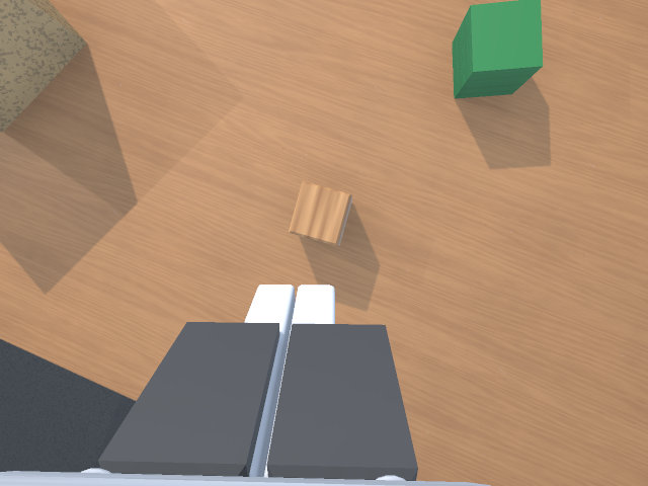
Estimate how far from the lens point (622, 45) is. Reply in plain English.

The camera is 22.3 cm from point (622, 45).

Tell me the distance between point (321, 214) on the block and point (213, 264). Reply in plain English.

Approximately 9.7 cm.

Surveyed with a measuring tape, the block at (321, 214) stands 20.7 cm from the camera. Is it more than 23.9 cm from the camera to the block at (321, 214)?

No

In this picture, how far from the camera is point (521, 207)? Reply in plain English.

It's 23 cm away.

